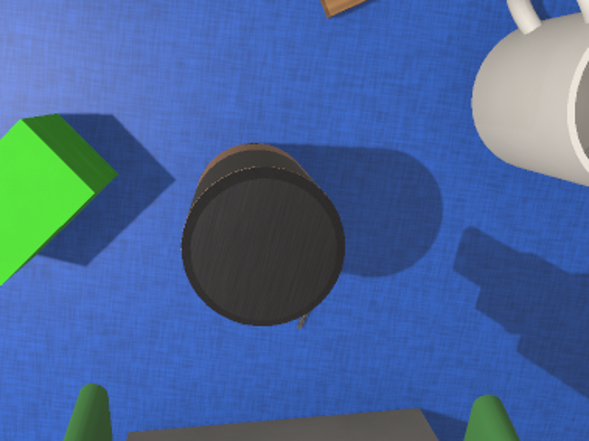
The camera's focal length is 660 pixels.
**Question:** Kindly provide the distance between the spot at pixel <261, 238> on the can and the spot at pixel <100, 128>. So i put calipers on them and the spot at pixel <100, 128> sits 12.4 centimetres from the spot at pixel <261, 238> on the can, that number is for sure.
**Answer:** 12.4 centimetres

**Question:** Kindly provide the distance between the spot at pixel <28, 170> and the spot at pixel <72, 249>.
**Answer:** roughly 7.1 centimetres

